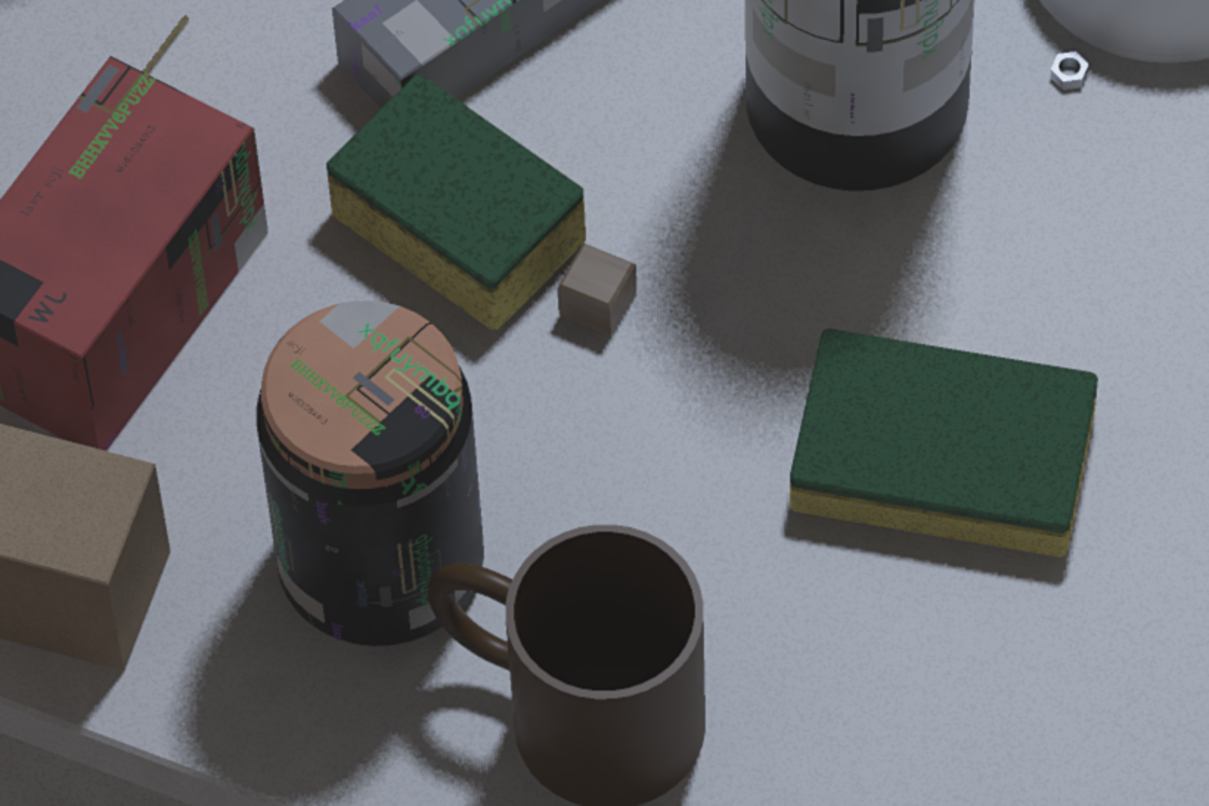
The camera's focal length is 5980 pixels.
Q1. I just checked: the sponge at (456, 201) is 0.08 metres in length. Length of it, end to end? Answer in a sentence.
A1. It's 0.08 metres long.

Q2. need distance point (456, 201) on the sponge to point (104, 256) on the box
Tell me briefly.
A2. 0.12 metres

